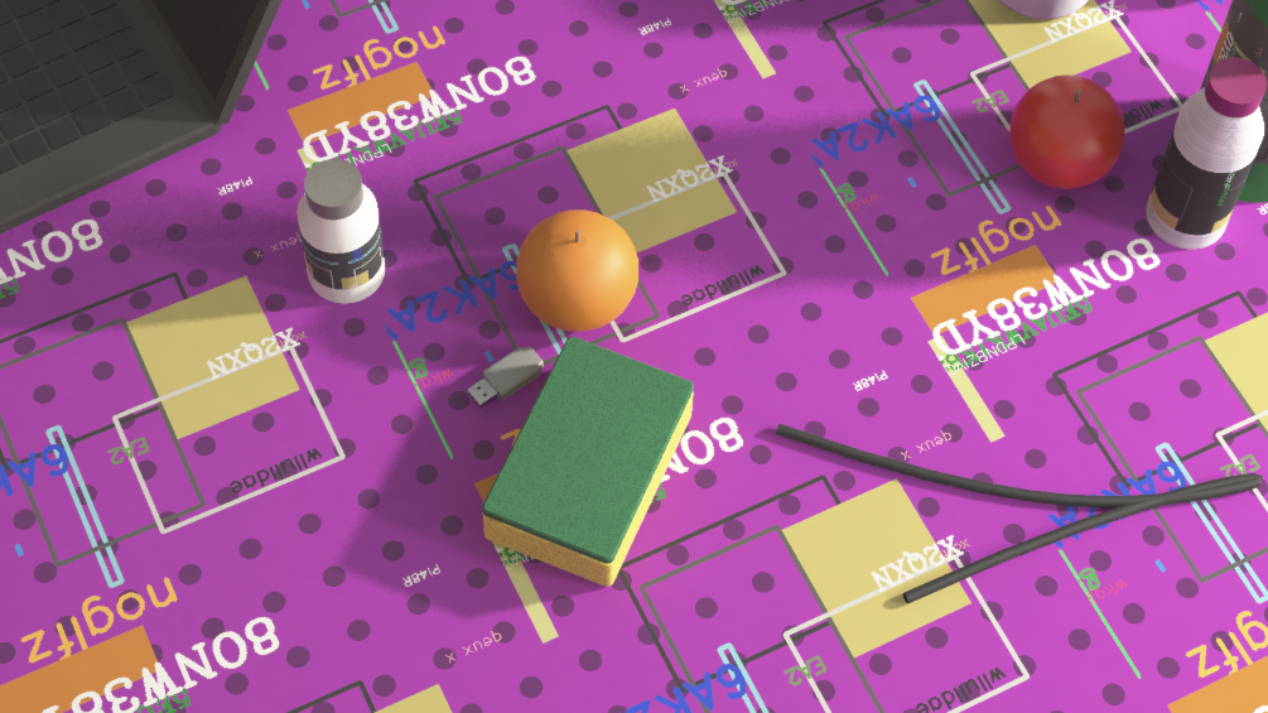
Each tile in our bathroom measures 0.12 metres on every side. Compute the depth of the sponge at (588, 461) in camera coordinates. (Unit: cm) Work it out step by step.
Actual size ≈ 7.7 cm
Opposite edges: (521, 428), (655, 491)
Size in the image = √((655 − 521)² + (491 − 428)²) = 148 px
Focal length ≈ 2480 px
Distance = focal length × actual size / size in the image = 2480 × 7.7 / 148 = 129.0 cm
